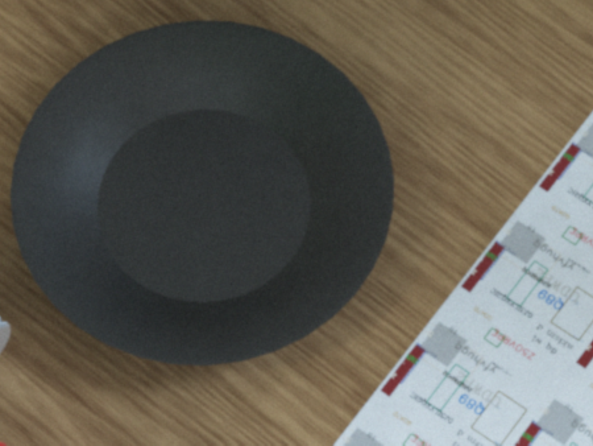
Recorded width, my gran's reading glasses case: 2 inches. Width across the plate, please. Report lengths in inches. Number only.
6.4
